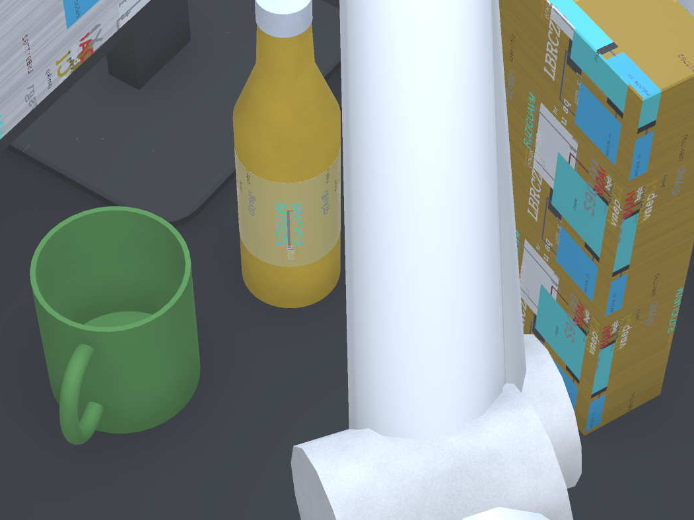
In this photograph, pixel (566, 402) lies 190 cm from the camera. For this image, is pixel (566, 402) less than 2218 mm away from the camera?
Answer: yes
